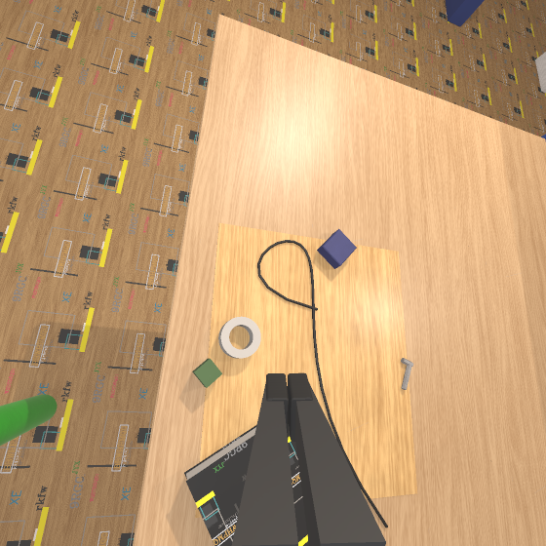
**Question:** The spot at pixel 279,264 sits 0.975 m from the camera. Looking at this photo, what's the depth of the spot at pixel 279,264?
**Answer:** Depth: 0.975 m.

